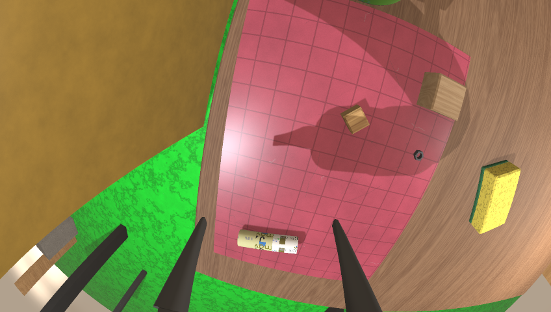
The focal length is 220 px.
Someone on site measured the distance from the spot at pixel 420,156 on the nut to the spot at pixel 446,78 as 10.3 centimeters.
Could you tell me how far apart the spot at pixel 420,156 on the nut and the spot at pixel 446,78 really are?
10.3 centimeters
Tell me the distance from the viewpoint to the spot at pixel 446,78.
16.1 centimeters
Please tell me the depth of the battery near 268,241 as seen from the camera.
27.7 centimeters
